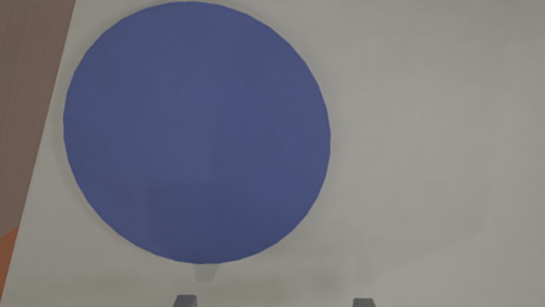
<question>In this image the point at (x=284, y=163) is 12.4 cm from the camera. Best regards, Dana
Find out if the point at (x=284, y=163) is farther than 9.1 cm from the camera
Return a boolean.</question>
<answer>true</answer>
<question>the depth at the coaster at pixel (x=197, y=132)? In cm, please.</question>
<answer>12.1 cm</answer>
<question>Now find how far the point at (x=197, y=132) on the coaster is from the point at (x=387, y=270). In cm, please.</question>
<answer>10.2 cm</answer>
